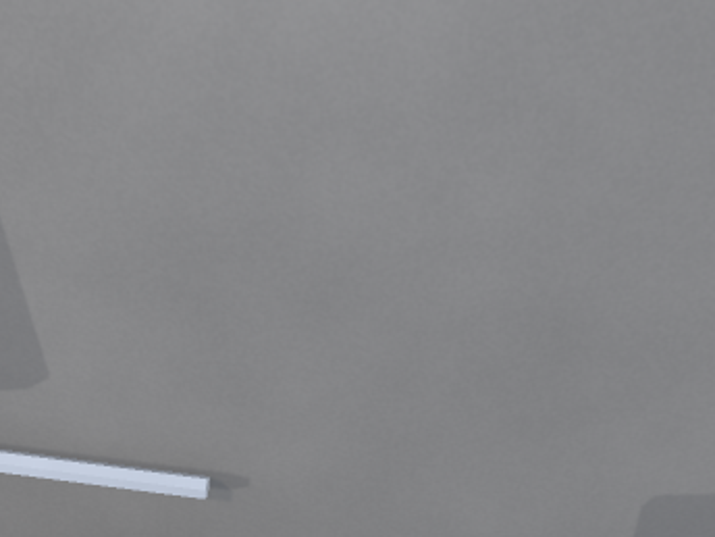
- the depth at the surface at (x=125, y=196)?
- 12.4cm
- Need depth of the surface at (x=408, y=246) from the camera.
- 12.7cm
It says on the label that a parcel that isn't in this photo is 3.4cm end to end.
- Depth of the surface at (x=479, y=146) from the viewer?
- 12cm
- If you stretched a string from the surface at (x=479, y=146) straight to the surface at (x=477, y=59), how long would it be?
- 1.1cm
